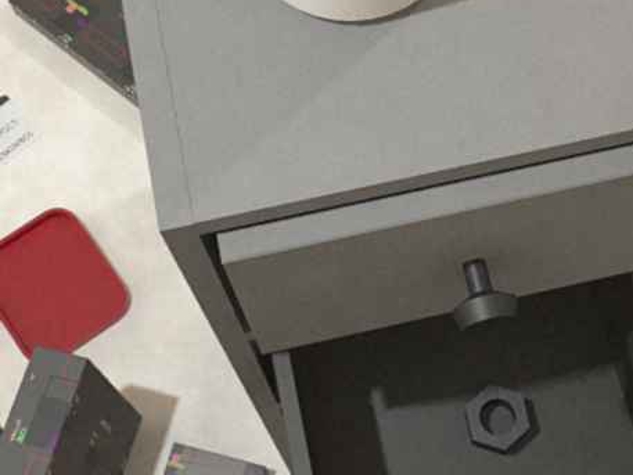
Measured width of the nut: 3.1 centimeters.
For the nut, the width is 3.1 centimeters.
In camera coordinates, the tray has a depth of 96.2 centimeters.
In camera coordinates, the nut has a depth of 64.7 centimeters.
